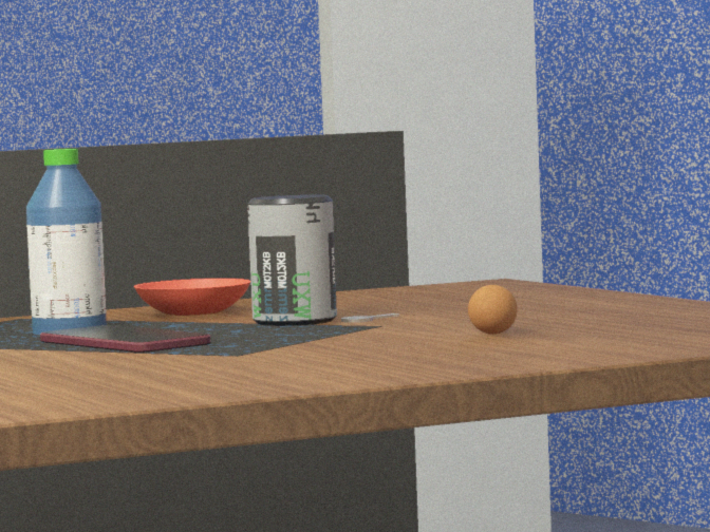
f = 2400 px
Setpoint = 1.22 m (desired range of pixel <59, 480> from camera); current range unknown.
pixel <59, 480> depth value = 2.56 m.
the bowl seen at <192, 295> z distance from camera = 2.19 m.
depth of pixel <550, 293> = 2.29 m.
